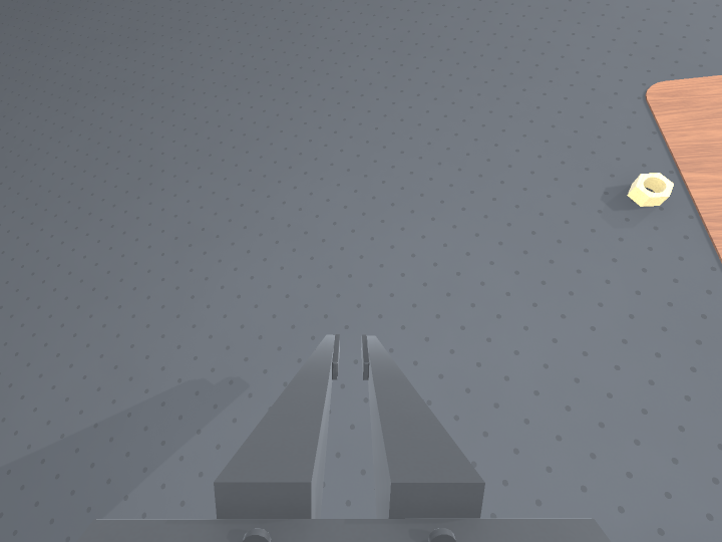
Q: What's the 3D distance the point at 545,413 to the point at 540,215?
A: ~12.9 centimeters
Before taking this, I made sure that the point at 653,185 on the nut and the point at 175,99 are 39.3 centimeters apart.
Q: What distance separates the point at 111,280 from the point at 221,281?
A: ~8.7 centimeters
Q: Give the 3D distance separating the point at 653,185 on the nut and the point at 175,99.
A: 39.3 centimeters
